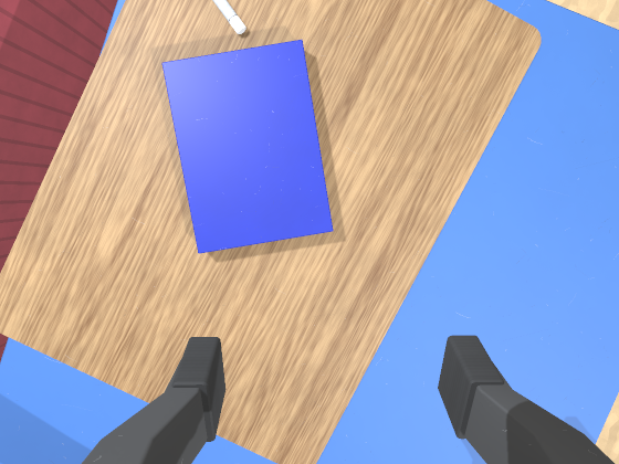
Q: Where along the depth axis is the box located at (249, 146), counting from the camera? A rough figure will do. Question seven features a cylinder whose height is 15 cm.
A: ~38 cm
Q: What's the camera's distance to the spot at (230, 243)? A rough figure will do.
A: ~39 cm
